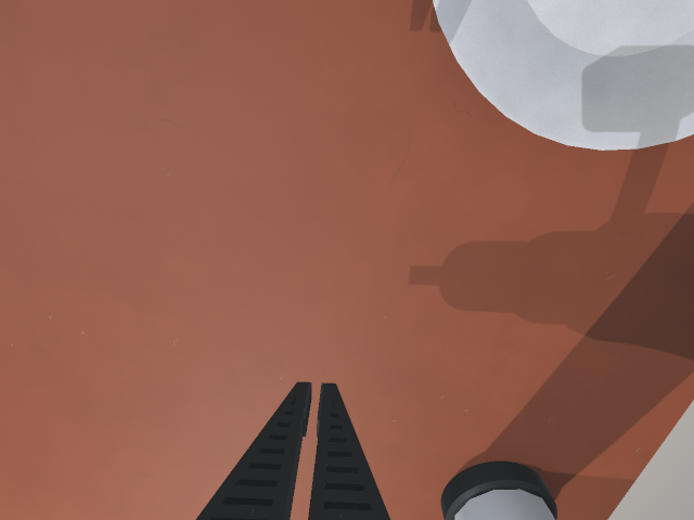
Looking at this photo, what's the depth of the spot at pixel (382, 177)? It's about 22.1 cm away.
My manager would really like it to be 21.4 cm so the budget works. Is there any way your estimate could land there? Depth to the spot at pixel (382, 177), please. About 22.1 cm from the camera.
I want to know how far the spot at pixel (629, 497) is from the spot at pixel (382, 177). ~214.5 cm
